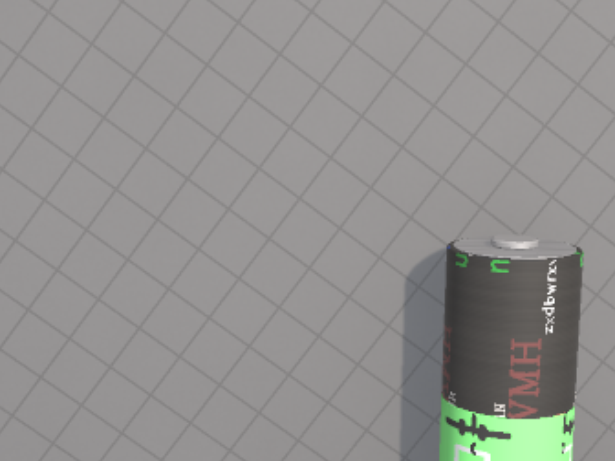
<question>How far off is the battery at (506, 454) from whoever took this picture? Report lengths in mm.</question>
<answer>175 millimetres</answer>
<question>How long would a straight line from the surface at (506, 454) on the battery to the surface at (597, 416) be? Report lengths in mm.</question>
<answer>30 millimetres</answer>
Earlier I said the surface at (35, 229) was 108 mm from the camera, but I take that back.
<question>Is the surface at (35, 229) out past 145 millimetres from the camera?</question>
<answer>yes</answer>
